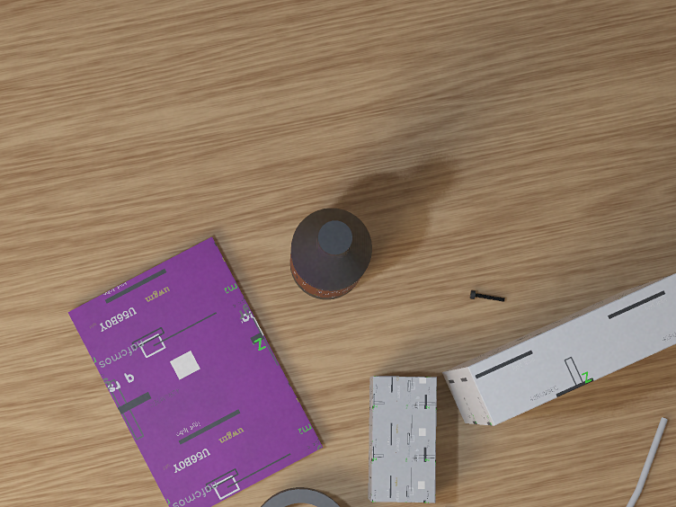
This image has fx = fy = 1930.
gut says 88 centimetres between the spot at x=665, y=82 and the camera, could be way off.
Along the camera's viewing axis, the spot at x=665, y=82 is 202 centimetres out.
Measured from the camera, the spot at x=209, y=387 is 196 centimetres away.
